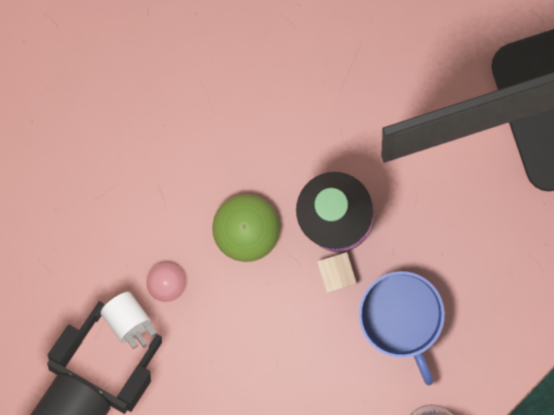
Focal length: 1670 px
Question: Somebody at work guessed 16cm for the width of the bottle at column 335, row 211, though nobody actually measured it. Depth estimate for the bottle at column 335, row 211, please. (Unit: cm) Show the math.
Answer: Physical size ≈ 7.5 cm
Edge pixels: (296, 211), (373, 211)
Apparent size = 373 - 296 = 77 px
Depth = focal length * physical size / apparent size = 1670 * 7.5 / 77 = 162.7 cm
